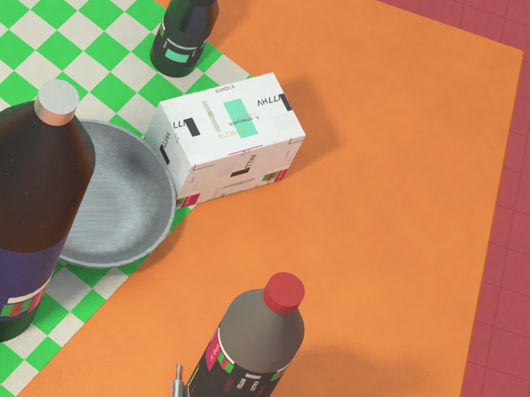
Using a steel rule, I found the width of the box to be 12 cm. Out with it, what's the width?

12 cm

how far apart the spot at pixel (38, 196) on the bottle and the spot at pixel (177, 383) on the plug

Around 27 cm

